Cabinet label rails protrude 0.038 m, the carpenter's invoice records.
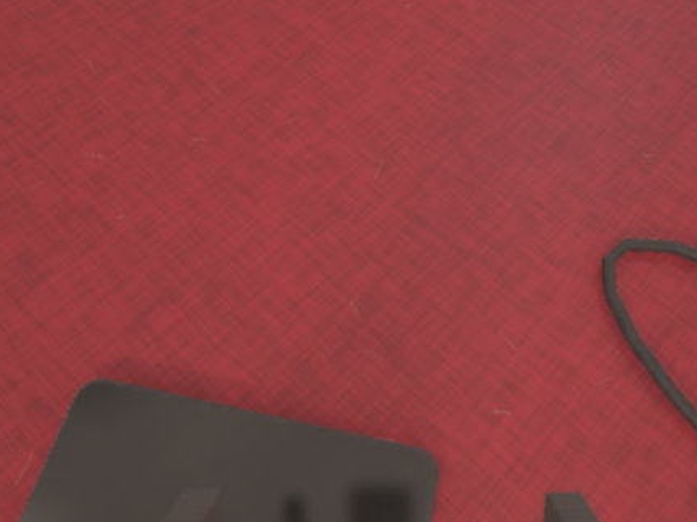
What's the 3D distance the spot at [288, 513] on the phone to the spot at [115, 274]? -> about 0.138 m
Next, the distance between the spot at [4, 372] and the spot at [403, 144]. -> about 0.215 m
